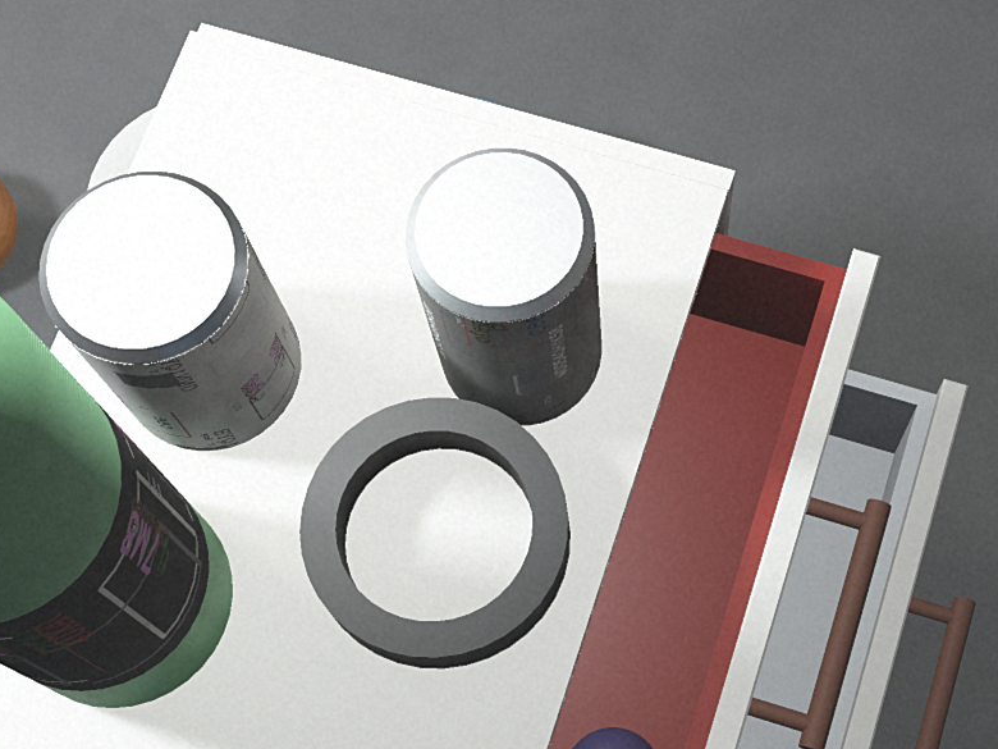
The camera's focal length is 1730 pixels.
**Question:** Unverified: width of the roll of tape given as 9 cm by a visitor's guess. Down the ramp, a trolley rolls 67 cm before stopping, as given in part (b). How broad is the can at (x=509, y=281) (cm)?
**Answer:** 6.3

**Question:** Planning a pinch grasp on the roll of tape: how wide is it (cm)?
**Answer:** 10.3

